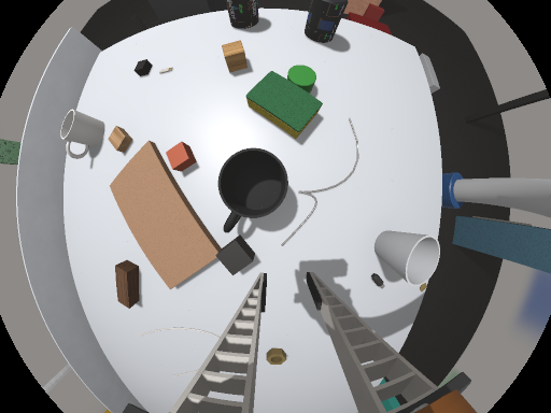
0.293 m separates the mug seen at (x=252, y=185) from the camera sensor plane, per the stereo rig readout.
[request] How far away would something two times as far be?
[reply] 0.586 m.
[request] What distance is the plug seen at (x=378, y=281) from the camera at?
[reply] Around 0.299 m.
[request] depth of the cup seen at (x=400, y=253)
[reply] Around 0.219 m.
